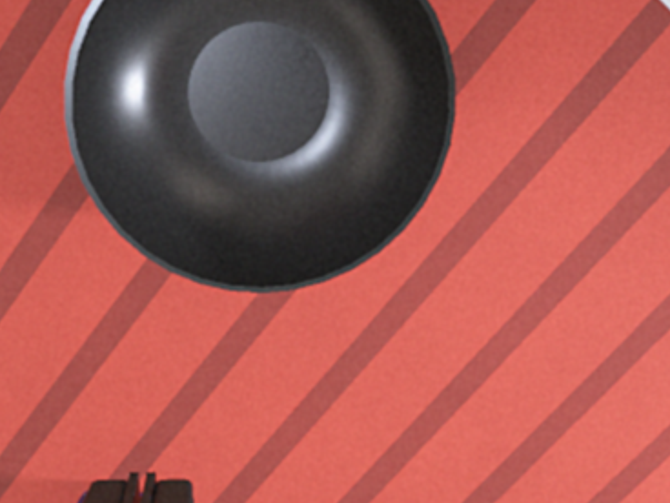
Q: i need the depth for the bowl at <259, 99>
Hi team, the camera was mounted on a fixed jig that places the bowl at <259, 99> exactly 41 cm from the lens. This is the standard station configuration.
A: 41 cm.
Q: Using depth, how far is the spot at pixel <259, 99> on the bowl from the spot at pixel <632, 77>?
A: Straight line: 18 cm.
